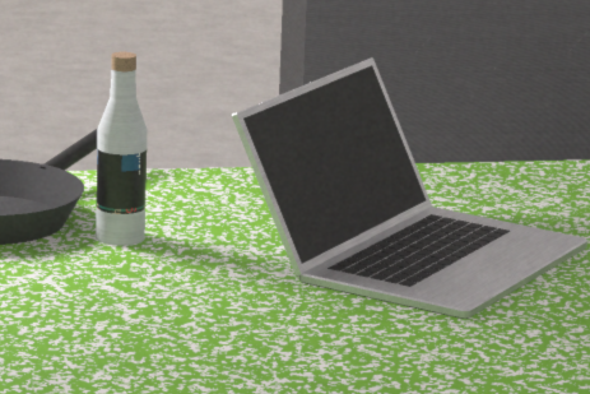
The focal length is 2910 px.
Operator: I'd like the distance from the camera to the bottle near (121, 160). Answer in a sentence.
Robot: The distance between the lens and the bottle near (121, 160) is 11 feet.
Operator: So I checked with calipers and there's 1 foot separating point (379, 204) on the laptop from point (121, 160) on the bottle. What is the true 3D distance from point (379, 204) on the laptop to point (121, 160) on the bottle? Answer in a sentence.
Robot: The 3D distance between point (379, 204) on the laptop and point (121, 160) on the bottle comes to 1 foot.
